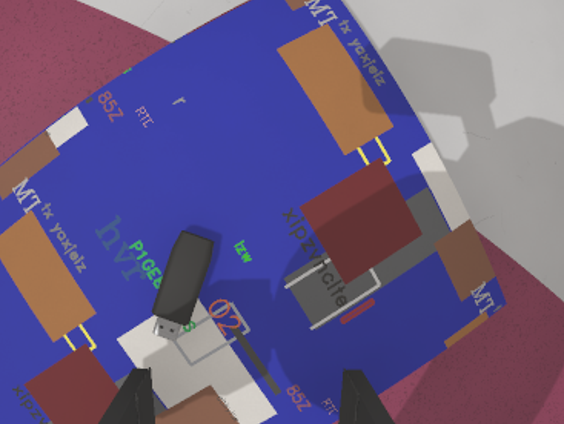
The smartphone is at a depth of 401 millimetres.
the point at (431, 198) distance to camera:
147 millimetres.
